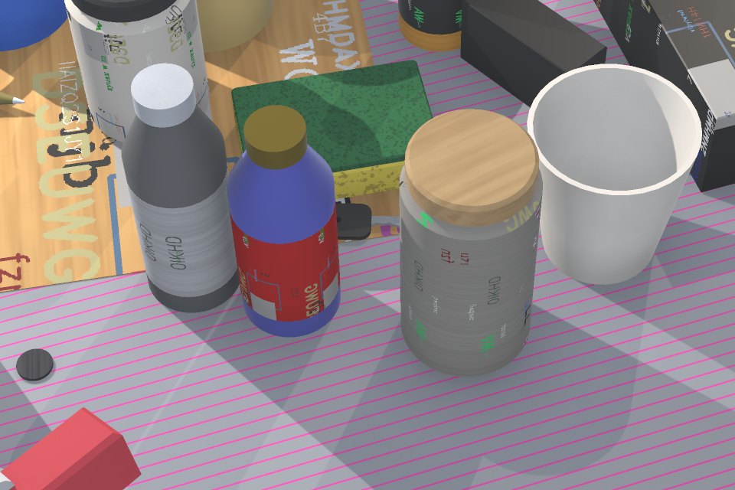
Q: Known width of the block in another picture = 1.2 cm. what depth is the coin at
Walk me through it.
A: True span ≈ 1.9 cm
Edge pixels: (18, 372), (51, 356)
Span in pixels = √((51 − 18)² + (372 − 356)²) = 37 px
Focal length ≈ 1710 px
Depth = focal length × true span ÷ span in pixels = 1710 × 1.9 ÷ 37 = 87.8 cm
